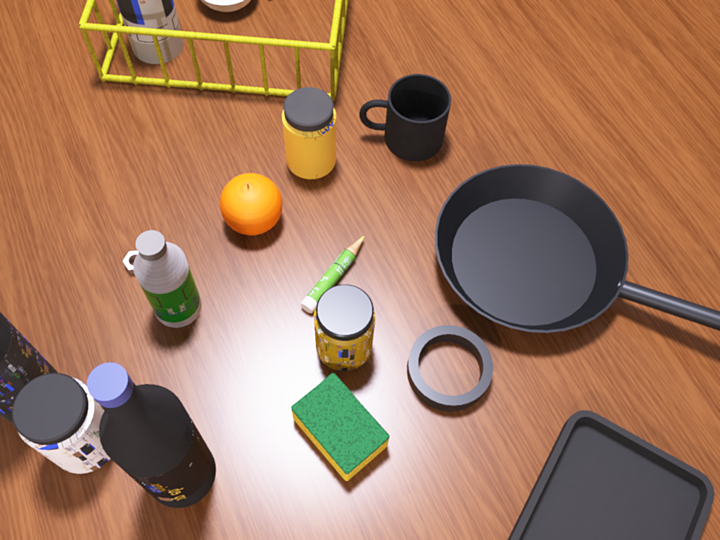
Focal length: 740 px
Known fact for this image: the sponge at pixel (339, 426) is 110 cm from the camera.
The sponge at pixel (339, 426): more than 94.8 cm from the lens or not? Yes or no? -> Yes.
